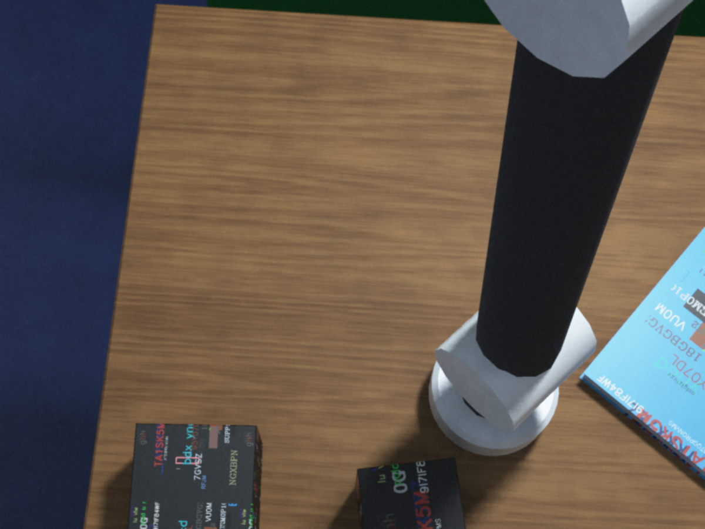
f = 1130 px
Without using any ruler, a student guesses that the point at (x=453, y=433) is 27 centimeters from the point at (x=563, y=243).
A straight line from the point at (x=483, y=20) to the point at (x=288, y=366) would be 60 centimeters long.
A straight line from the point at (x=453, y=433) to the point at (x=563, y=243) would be 31 centimeters long.
